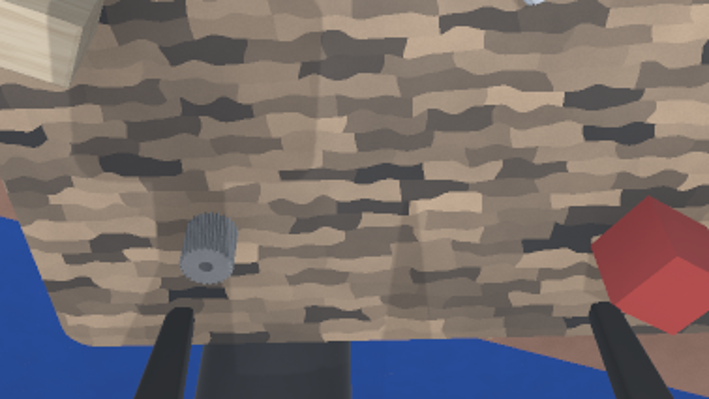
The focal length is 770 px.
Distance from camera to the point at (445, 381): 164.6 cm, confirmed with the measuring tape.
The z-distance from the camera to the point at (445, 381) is 164.6 cm.
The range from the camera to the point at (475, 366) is 161.2 cm.
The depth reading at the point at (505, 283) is 33.5 cm.
